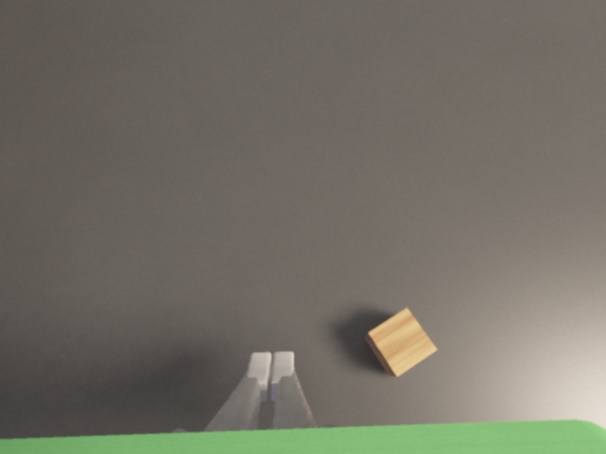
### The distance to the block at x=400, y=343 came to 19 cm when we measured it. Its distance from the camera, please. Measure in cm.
19 cm.

